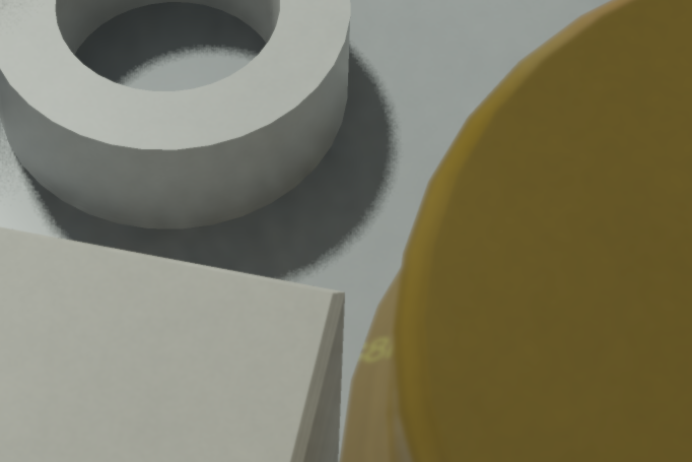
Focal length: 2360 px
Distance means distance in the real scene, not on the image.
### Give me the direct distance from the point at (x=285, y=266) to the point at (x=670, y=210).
17.3 cm

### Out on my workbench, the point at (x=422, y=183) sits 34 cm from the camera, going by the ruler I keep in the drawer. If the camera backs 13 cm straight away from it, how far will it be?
47 cm

